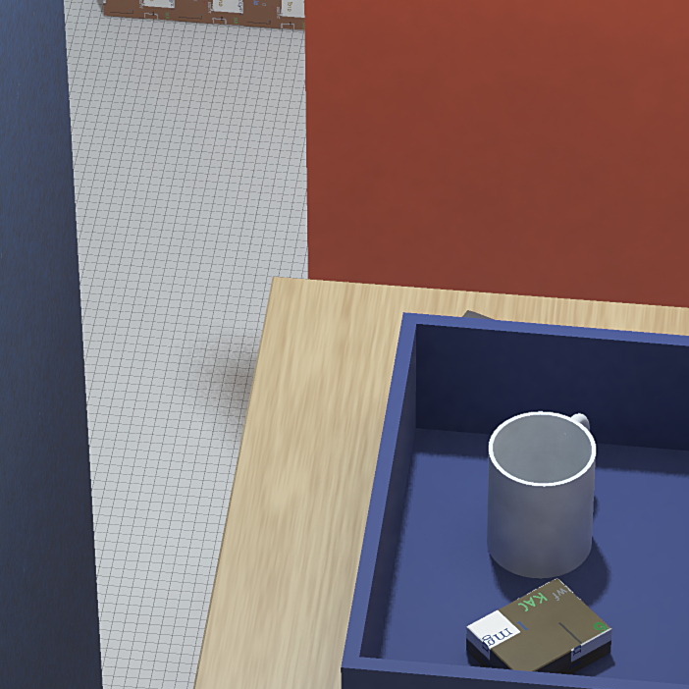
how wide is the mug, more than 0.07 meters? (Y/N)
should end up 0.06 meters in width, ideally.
Y
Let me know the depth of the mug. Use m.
3.7 meters
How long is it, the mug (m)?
0.13 meters
